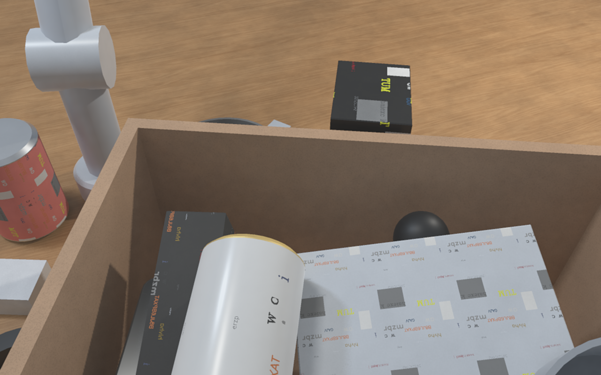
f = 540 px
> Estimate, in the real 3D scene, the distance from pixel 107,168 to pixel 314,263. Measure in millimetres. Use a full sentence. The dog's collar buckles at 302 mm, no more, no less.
Pixel 107,168 and pixel 314,263 are 167 mm apart.
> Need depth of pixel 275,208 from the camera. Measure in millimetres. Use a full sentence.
Pixel 275,208 sits 483 mm from the camera.
